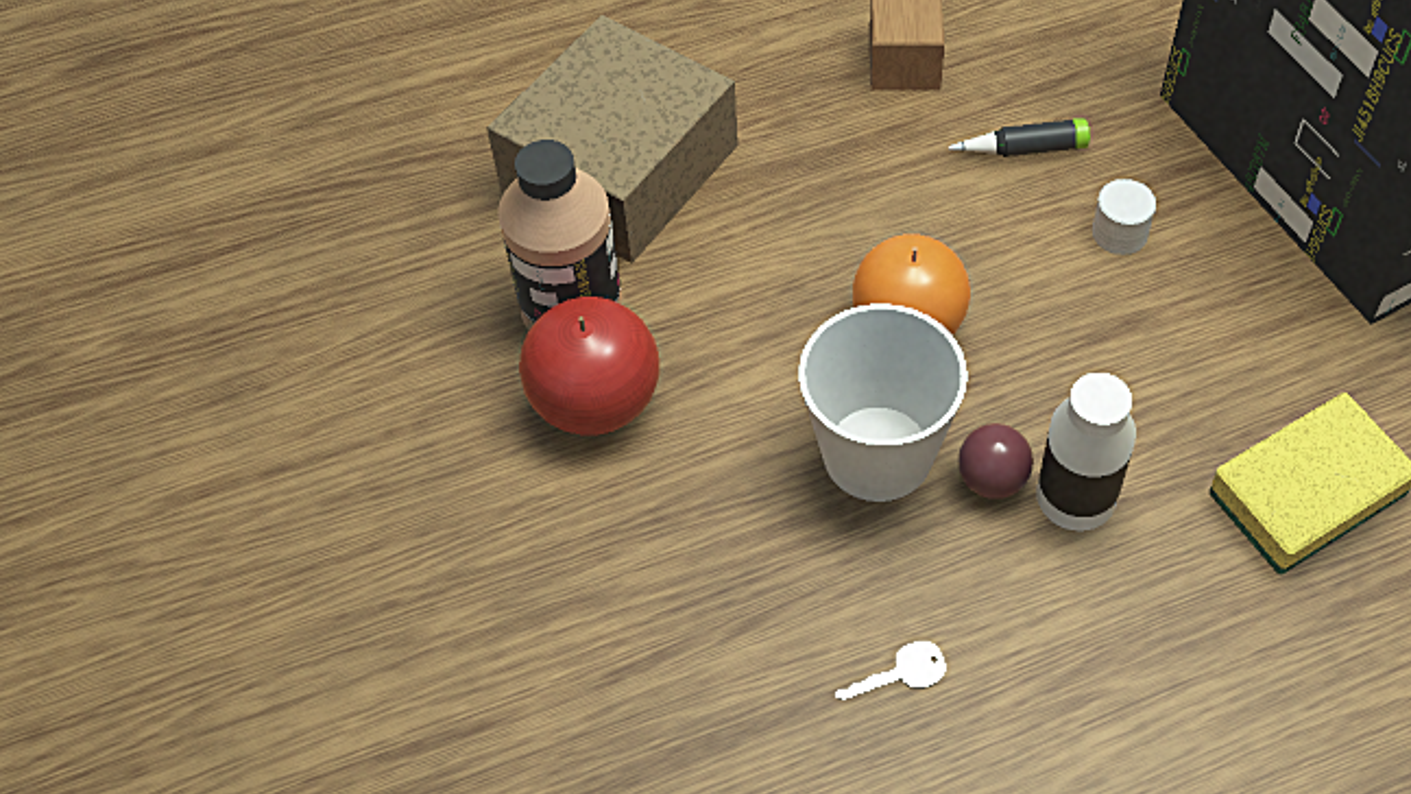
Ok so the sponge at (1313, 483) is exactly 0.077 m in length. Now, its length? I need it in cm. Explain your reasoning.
True span: about 7.7 cm (your figure)
Answer: 7.7 cm
